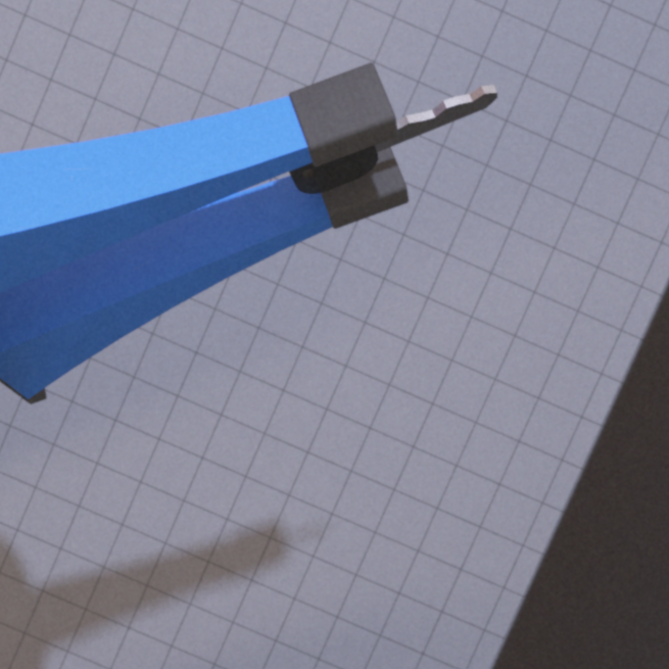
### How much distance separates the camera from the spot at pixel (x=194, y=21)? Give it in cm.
53 centimetres

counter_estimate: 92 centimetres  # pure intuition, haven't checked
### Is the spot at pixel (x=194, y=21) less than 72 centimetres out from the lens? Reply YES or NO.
YES

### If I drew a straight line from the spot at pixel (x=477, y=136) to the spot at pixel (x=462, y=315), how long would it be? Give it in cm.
9 centimetres

